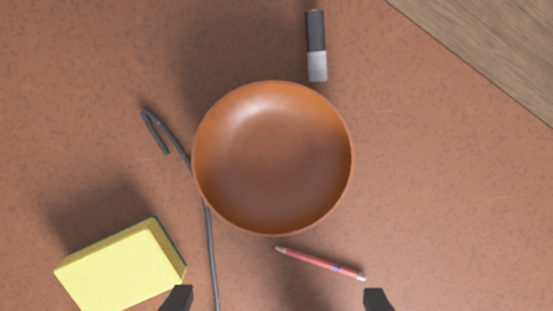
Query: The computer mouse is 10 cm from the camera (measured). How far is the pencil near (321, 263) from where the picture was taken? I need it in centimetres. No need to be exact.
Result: 42 cm or so.
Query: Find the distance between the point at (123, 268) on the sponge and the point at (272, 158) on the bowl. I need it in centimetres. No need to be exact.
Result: Close to 20 cm.
